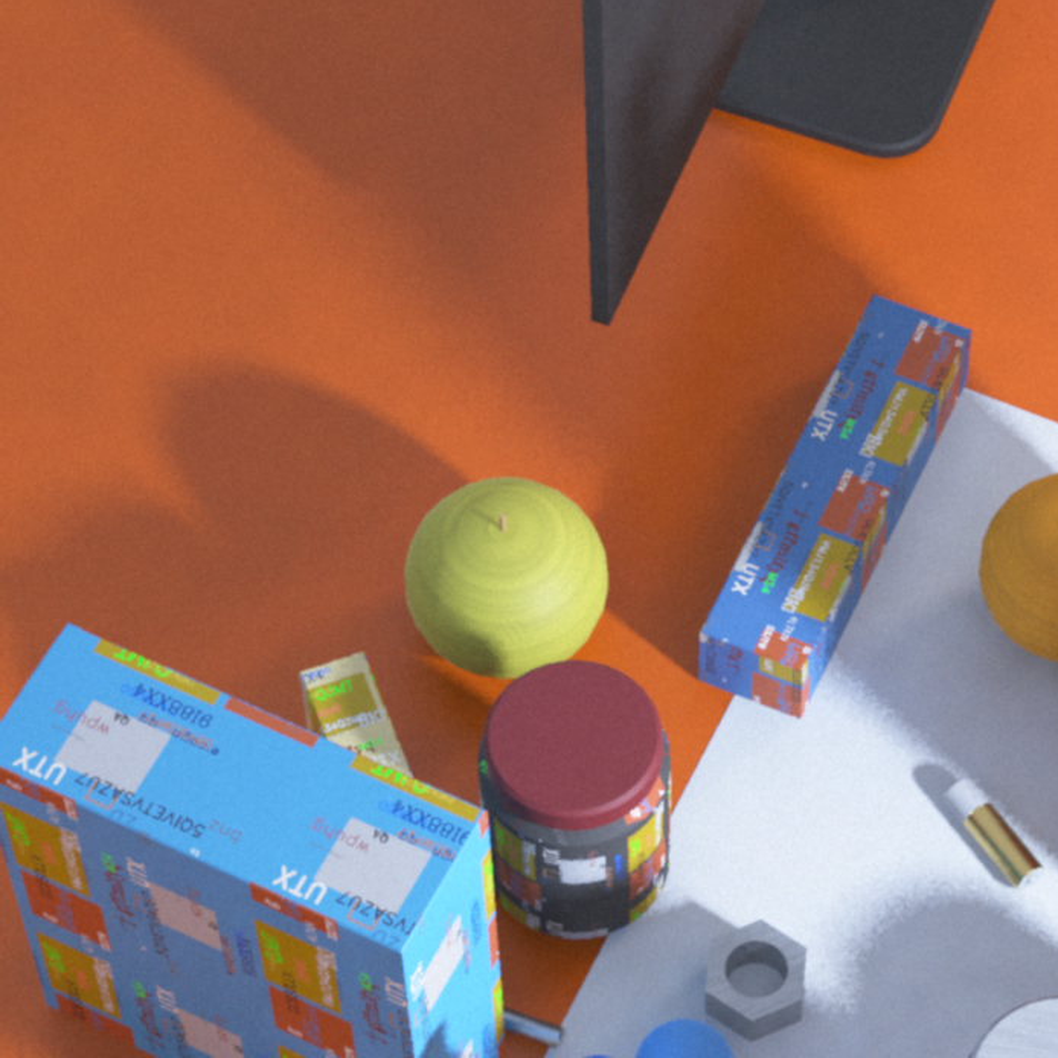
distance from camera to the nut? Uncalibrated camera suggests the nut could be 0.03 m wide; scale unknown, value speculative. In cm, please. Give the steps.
Physical size ≈ 3.8 cm
Endpoints: (708, 976), (803, 984)
Size in pixels = √((803 − 708)² + (984 − 976)²) = 95 px
Focal length ≈ 4270 px
Depth = focal length × physical size ÷ size in pixels = 4270 × 3.8 ÷ 95 = 170.8 cm
